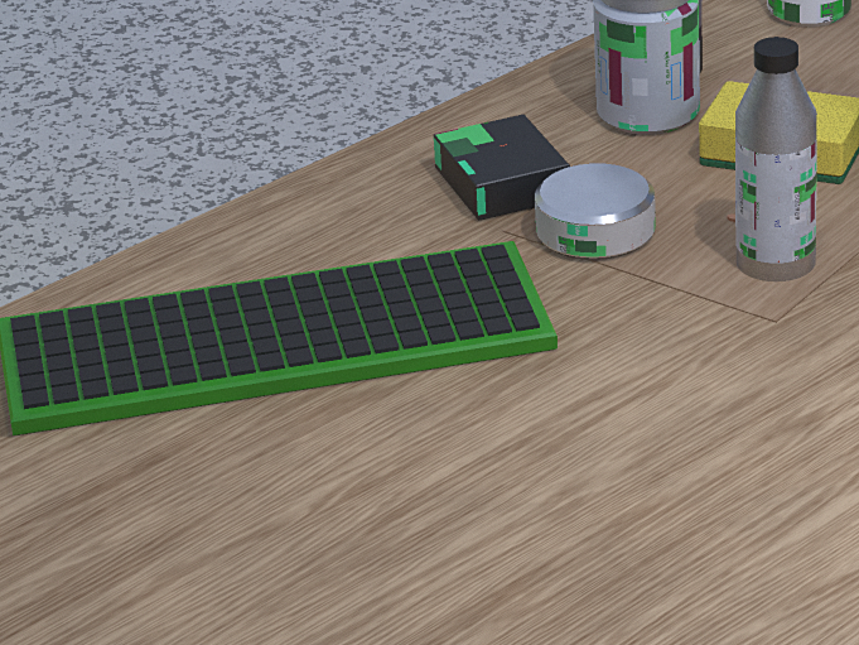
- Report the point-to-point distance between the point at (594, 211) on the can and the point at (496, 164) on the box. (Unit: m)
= 0.1
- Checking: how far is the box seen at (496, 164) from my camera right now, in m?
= 2.1
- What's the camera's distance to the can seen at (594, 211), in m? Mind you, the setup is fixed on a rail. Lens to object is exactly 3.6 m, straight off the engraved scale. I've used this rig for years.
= 3.6
